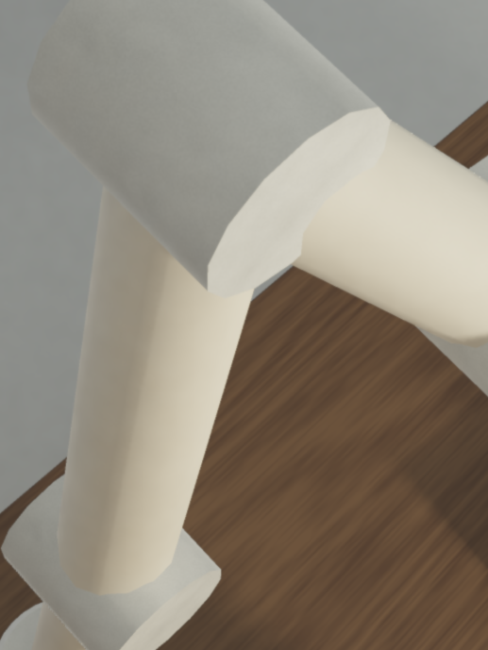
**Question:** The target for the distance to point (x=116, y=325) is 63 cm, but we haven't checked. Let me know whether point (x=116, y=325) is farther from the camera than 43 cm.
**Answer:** Yes.

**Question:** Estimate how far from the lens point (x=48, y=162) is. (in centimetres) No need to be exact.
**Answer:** About 206 cm.

